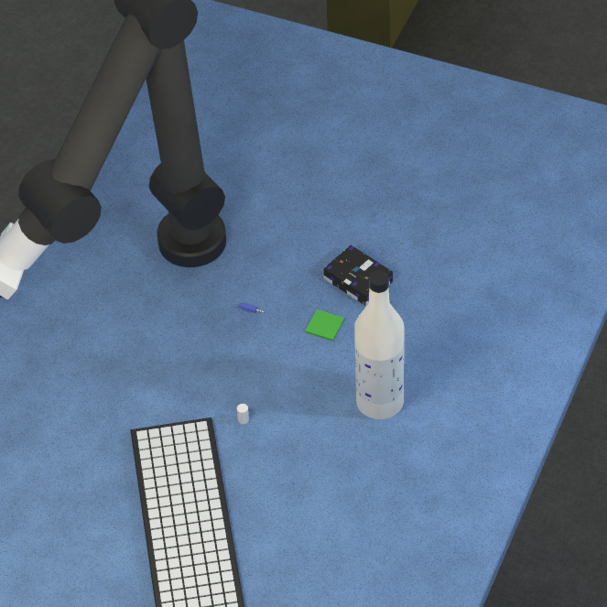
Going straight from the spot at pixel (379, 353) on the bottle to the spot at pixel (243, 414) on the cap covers 26 cm.
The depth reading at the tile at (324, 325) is 360 cm.
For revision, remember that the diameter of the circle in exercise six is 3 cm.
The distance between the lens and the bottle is 335 cm.
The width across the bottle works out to 7 cm.
